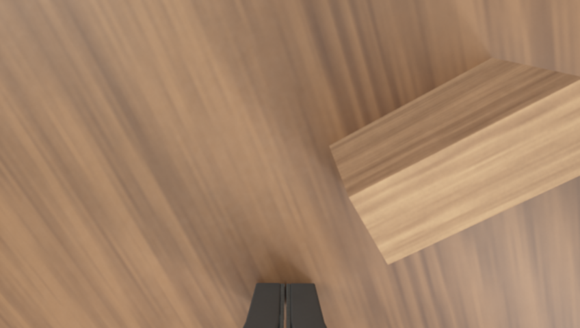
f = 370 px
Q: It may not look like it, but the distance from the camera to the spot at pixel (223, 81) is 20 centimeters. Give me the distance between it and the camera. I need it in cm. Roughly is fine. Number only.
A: 20
